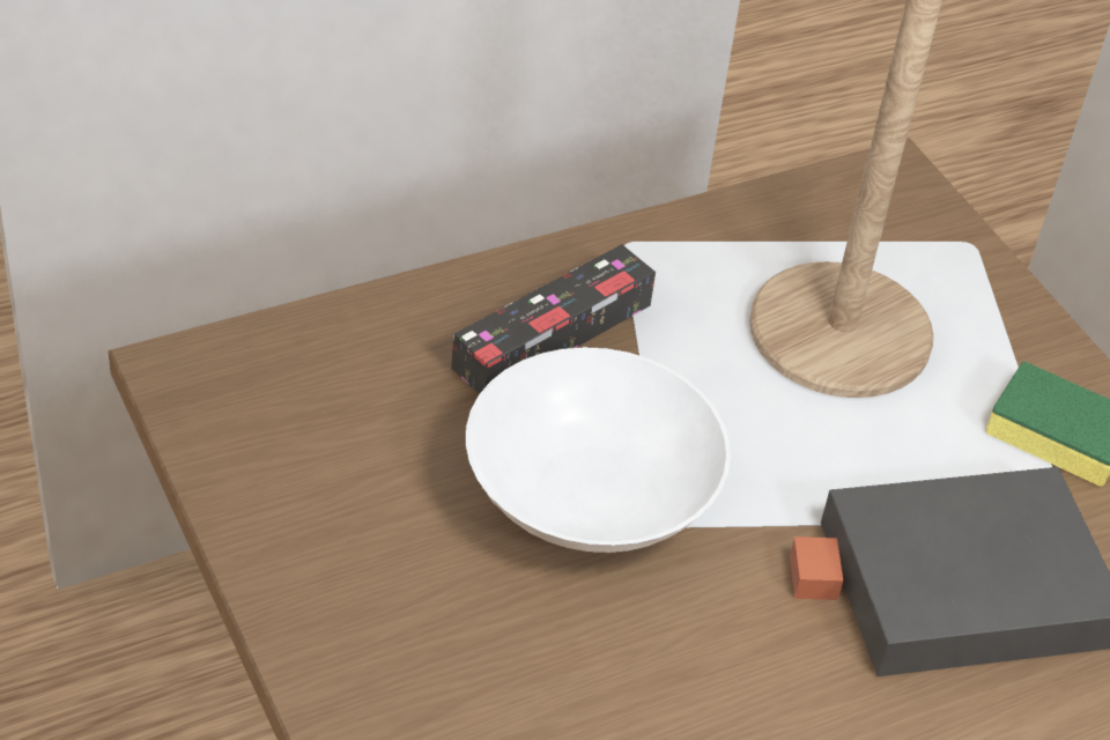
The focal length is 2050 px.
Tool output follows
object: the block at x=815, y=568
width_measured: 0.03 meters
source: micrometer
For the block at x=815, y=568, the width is 0.03 meters.
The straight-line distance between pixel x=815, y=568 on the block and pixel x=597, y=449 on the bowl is 0.16 meters.
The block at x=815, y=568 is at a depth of 1.23 meters.
